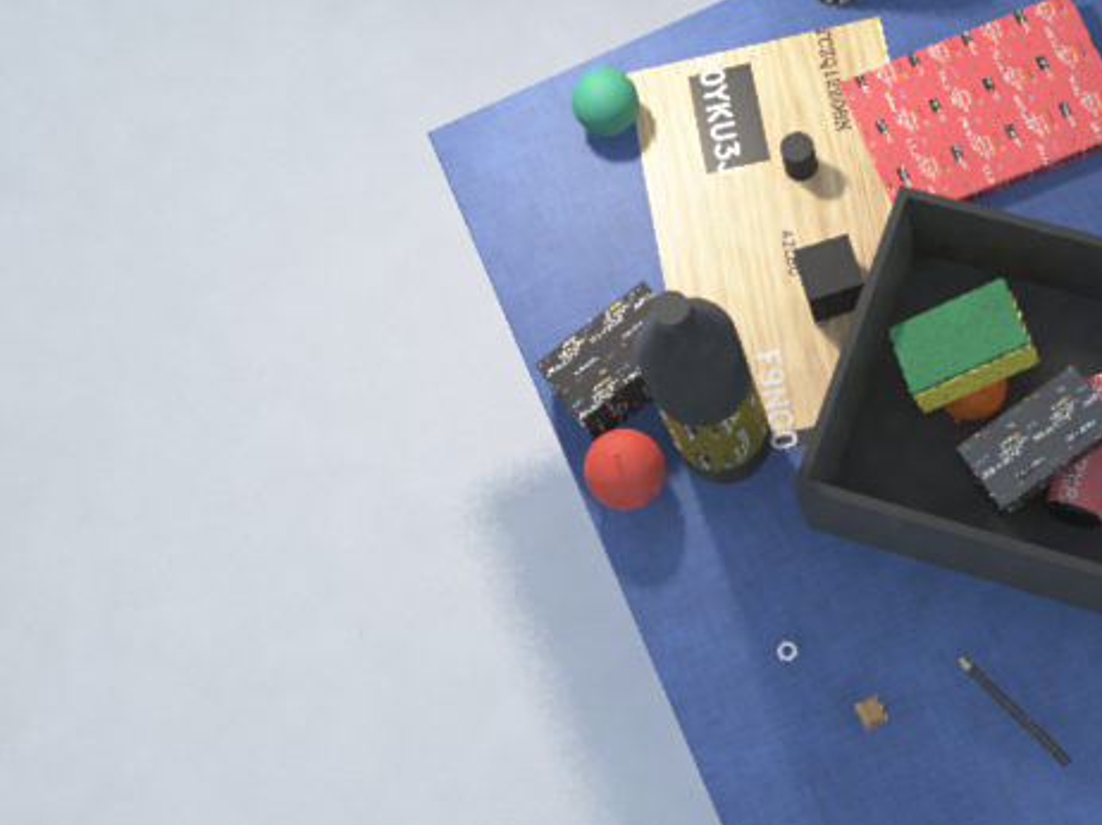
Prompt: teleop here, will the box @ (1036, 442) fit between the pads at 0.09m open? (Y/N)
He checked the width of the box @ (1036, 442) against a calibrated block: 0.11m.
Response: N

